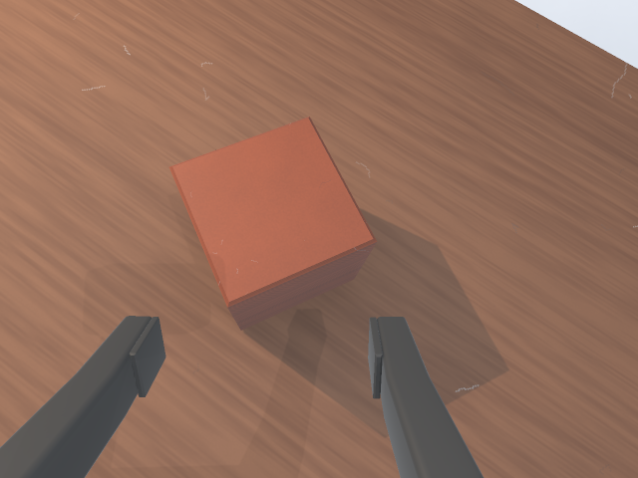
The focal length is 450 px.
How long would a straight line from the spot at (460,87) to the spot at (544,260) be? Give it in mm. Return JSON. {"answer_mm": 105}
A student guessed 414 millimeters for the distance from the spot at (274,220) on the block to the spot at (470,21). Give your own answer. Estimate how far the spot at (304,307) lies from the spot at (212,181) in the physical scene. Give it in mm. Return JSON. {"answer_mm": 74}
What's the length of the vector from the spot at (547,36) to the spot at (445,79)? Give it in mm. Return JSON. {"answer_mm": 75}
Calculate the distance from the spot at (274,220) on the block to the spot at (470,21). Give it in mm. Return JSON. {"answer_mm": 196}
